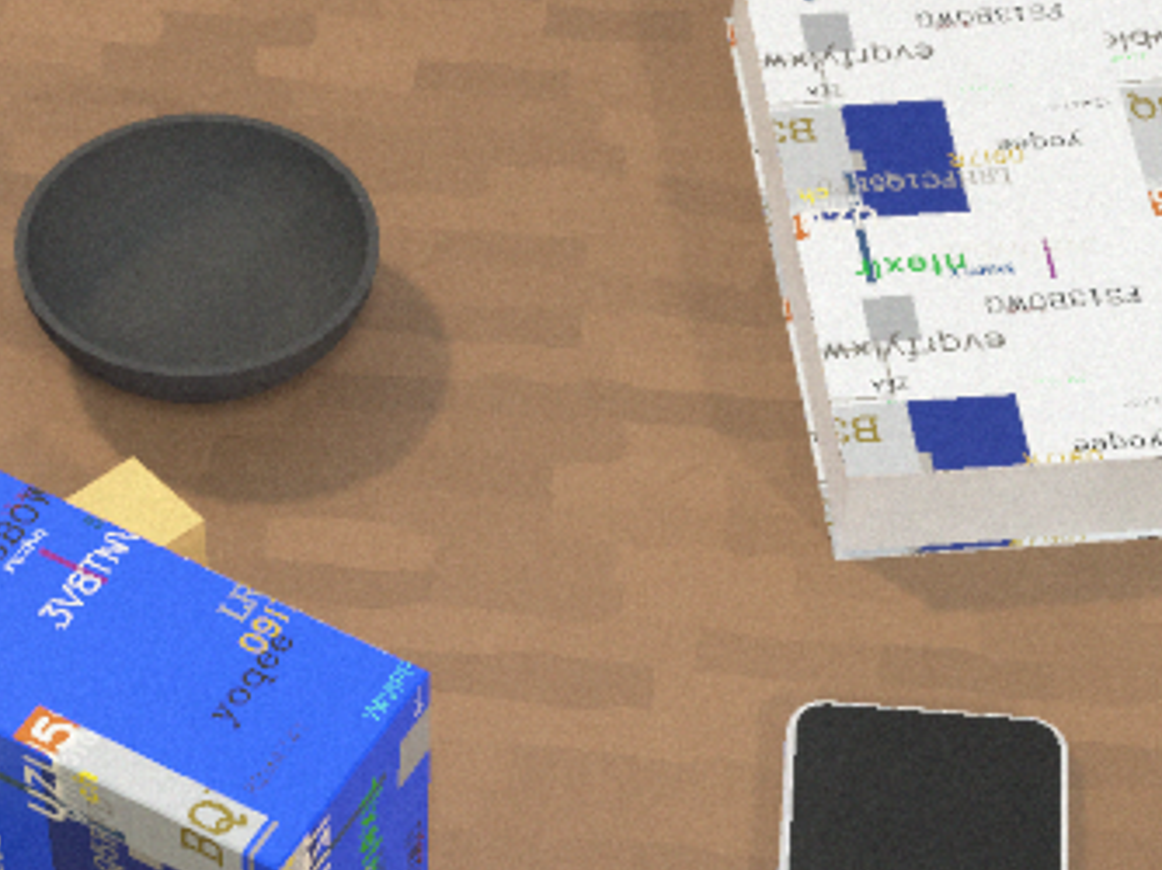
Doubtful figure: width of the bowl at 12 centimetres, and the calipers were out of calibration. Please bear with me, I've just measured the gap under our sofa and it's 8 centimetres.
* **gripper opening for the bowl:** 10 centimetres
